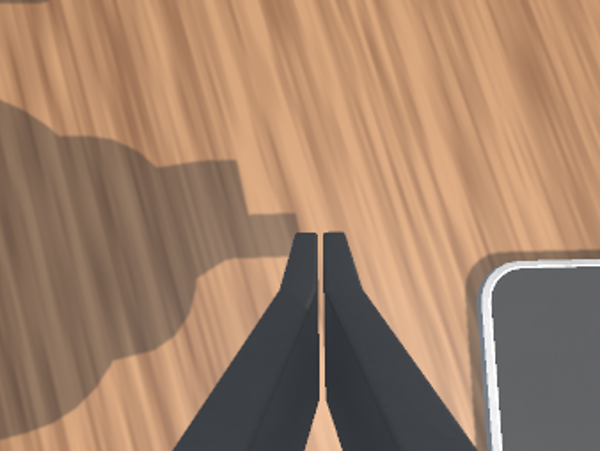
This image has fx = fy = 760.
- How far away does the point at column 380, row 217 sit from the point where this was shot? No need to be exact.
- 20 cm
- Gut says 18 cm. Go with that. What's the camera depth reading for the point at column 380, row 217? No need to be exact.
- 20 cm
